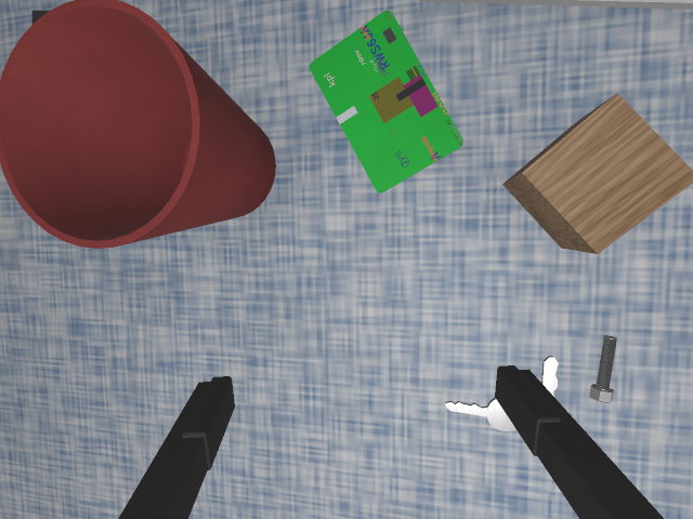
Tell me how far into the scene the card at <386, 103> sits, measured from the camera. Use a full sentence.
The range from the camera to the card at <386, 103> is 21.4 centimeters.
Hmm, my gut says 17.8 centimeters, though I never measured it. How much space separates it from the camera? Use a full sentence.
The range from the camera to the card at <386, 103> is 21.4 centimeters.
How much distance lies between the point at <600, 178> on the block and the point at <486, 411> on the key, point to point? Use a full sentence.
The distance from the point at <600, 178> on the block to the point at <486, 411> on the key is 13.4 centimeters.
